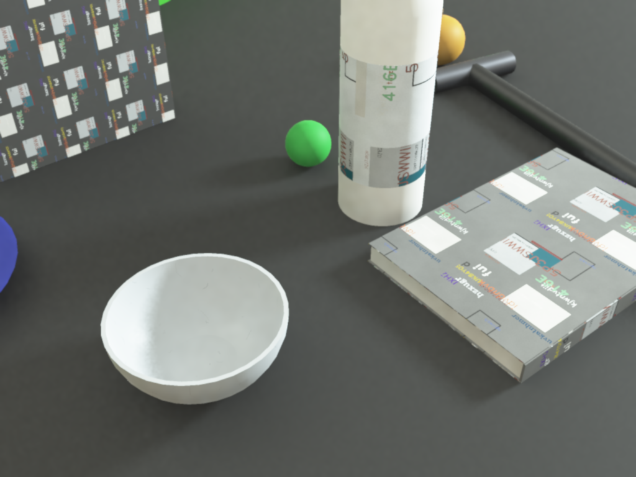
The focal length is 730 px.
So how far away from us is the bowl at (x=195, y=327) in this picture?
roughly 530 mm

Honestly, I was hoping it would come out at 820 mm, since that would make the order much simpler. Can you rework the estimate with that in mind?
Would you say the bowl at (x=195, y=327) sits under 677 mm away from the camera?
yes

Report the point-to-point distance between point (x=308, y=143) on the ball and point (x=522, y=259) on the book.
roughly 226 mm

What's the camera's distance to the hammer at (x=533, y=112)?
roughly 743 mm

